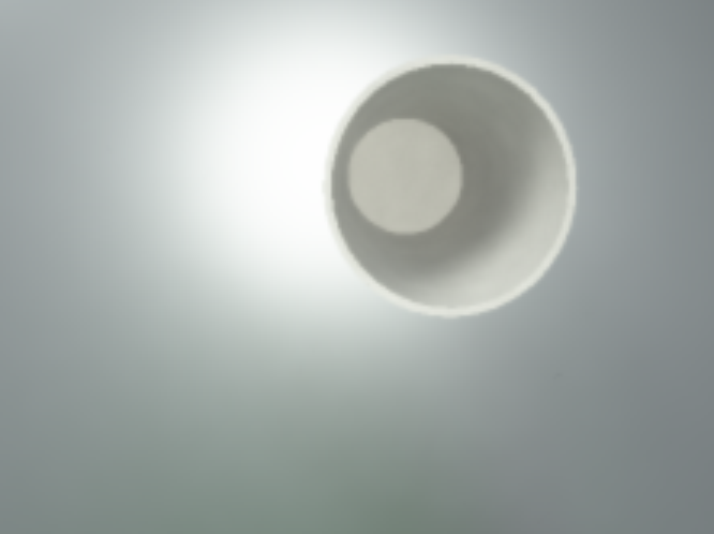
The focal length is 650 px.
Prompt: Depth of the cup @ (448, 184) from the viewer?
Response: 12.6 inches

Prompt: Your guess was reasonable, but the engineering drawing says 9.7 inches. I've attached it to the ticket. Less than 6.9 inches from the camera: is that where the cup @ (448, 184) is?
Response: no

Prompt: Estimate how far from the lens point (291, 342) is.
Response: 10 inches

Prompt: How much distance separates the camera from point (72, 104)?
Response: 9.1 inches

